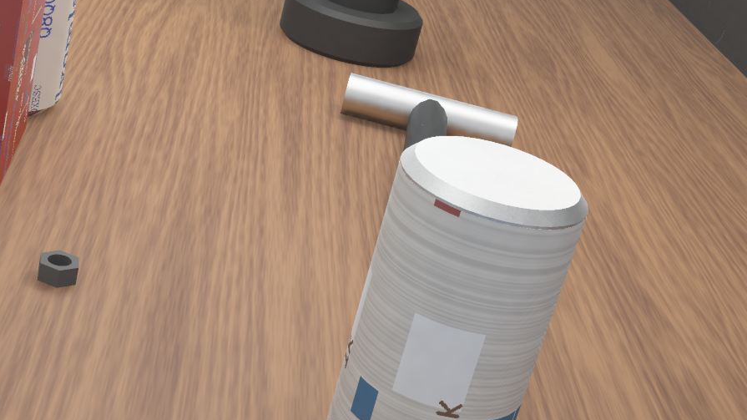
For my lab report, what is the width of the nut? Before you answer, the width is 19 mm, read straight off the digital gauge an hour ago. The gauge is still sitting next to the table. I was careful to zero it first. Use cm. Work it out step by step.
True span ≈ 1.9 cm (given)
No estimate is needed, so the answer is 1.9 cm.
